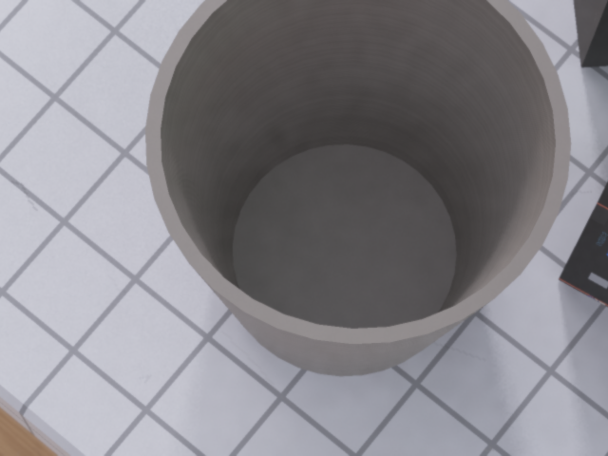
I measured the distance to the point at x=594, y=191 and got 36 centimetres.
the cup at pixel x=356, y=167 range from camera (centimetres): 35.8
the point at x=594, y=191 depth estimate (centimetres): 36
